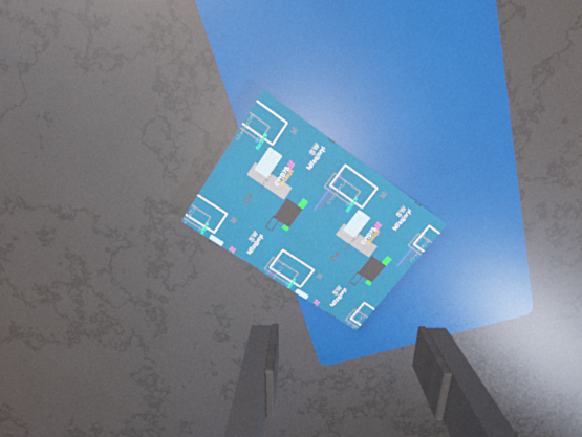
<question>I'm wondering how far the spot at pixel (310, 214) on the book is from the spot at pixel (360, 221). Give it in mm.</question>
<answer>47 mm.</answer>
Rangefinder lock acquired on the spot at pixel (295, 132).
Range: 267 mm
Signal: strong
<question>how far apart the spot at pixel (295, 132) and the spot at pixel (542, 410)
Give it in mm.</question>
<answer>431 mm.</answer>
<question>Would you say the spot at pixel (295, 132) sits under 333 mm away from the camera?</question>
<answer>Yes.</answer>
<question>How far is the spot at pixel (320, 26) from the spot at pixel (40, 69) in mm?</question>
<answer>243 mm.</answer>
